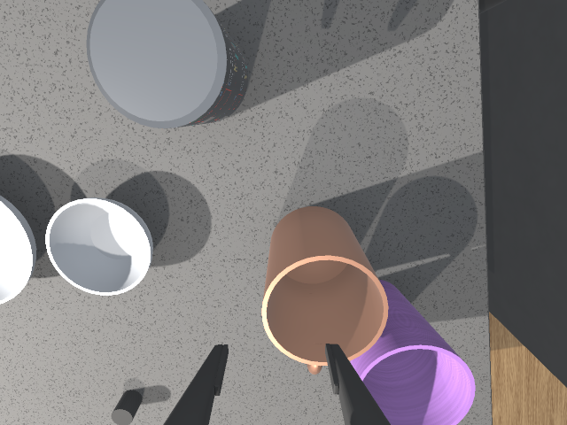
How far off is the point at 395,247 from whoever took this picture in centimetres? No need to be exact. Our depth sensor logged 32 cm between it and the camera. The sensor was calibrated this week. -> 32 cm
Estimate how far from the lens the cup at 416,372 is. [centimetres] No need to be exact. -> 28 cm
